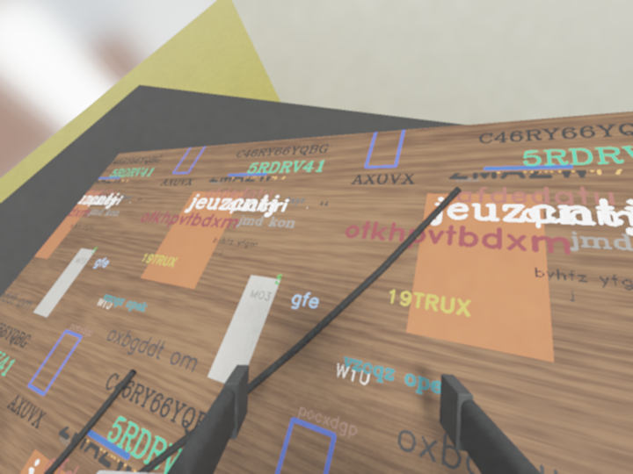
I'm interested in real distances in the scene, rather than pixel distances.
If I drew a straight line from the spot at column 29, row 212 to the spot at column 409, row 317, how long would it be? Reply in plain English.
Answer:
I get 48.5 cm.
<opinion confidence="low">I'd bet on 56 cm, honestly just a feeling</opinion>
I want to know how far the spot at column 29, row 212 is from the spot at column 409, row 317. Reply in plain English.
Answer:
They're about 48.5 cm apart.
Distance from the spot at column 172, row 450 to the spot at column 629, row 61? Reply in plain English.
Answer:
About 56 cm.
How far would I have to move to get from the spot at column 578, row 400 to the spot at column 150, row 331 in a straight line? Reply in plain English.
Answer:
Just about 23.4 cm.
